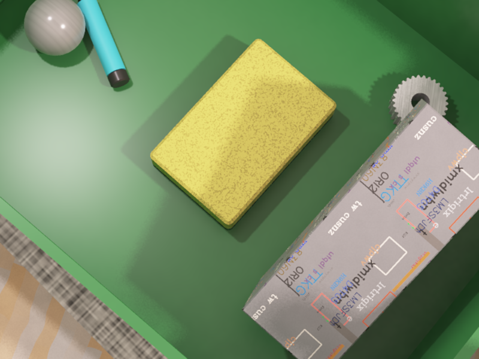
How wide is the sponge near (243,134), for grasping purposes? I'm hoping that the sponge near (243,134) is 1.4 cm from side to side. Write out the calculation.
Distance from the camera ~ 73.1 cm
Edge pixels: (202, 96), (284, 169)
Size in pixels = sqrt((284 - 202)**2 + (169 - 96)**2) = 110 px
Focal length ~ 1060 px
Actual size = distance from the camera * size in pixels / focal length = 73.1 * 110 / 1060 = 7.6 cm
